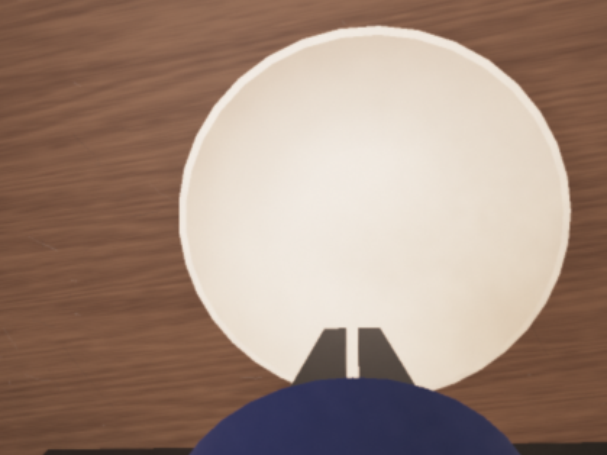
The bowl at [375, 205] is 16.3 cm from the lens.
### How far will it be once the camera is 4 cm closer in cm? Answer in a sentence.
It works out to 12.3 cm.

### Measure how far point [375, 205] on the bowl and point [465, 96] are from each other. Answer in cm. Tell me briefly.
Straight line: 5.2 cm.

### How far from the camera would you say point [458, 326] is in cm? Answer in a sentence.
That's 15.9 cm.

